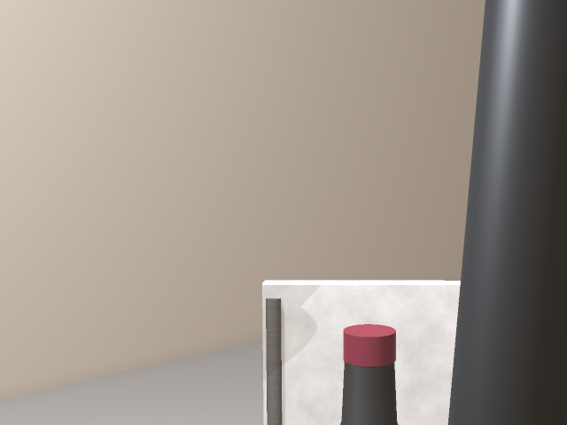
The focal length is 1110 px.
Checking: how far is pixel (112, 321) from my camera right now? roughly 4416 millimetres
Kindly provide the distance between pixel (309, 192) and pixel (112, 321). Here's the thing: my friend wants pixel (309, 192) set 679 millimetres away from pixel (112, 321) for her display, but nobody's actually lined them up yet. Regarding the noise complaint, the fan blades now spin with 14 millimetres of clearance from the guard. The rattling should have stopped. roughly 1156 millimetres
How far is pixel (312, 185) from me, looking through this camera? roughly 5079 millimetres
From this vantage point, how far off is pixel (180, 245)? roughly 4604 millimetres
